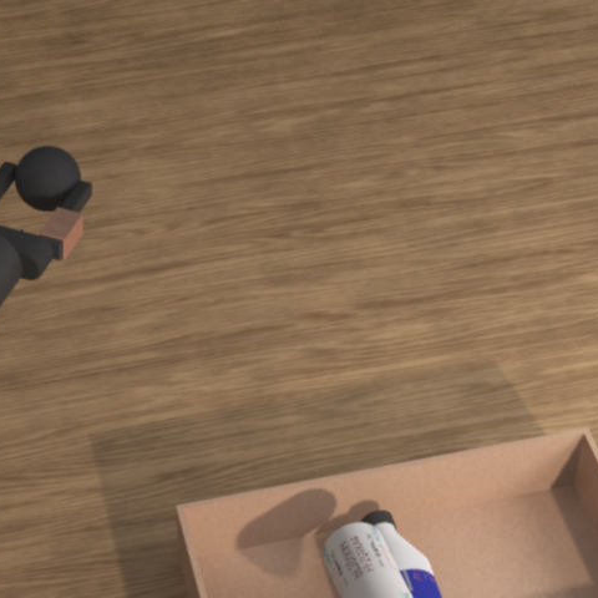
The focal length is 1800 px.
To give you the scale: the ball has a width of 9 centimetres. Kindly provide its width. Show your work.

Real span = 9.0 cm (your figure)
So the width is 9.0 cm.
